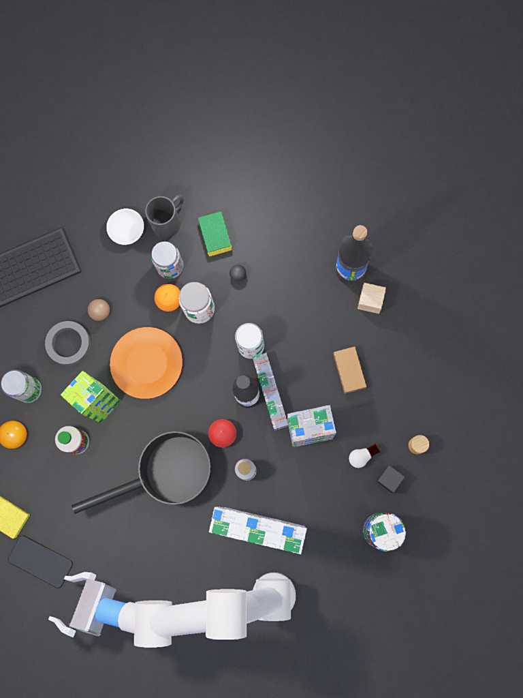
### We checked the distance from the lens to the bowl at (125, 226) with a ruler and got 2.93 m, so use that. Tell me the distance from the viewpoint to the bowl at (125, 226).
2.93 m from the camera.

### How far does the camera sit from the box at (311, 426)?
That's 2.56 m.

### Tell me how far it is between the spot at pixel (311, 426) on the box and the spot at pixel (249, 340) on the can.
Straight line: 0.35 m.

